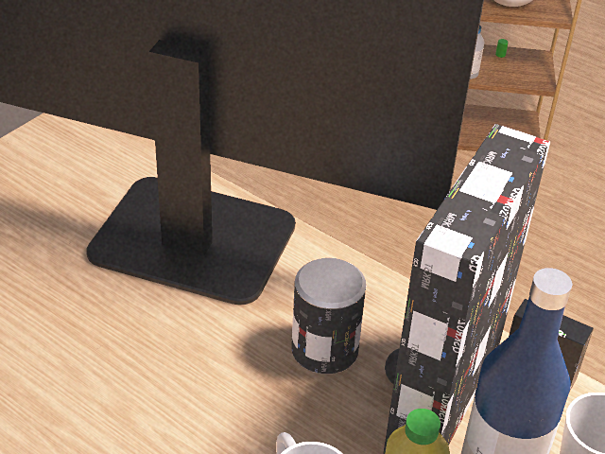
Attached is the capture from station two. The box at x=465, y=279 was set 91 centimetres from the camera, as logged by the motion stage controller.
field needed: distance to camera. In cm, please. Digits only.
91

